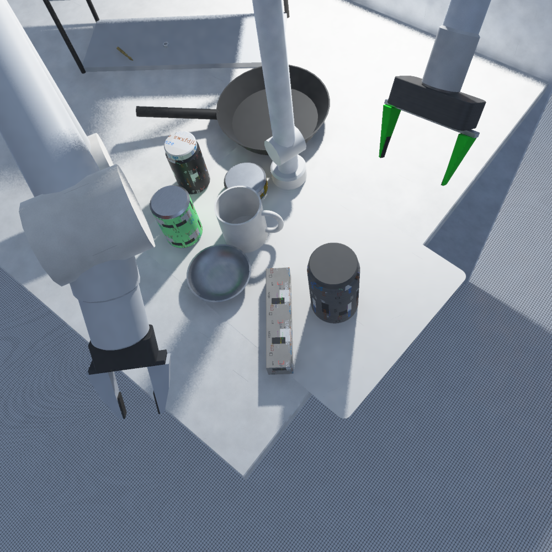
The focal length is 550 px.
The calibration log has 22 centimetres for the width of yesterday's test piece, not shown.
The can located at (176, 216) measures 7.1 centimetres across.
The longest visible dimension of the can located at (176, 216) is 12.2 centimetres.
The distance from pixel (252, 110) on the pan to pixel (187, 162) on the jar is 25.6 centimetres.
